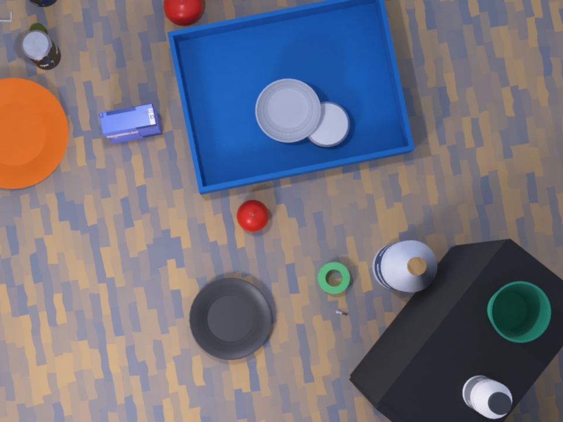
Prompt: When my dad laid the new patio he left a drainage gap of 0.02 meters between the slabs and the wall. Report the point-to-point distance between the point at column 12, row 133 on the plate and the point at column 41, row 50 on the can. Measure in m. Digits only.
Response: 0.2

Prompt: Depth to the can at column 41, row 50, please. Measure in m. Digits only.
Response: 2.32

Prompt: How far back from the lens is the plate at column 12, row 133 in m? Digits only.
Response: 2.45

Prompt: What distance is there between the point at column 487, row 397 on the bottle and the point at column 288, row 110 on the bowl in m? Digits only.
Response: 0.81

